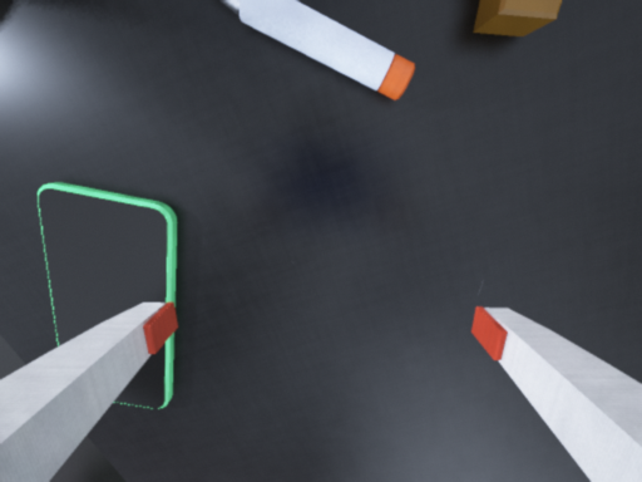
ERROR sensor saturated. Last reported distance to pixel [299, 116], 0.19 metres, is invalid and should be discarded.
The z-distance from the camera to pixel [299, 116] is 0.145 metres.
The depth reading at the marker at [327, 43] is 0.12 metres.
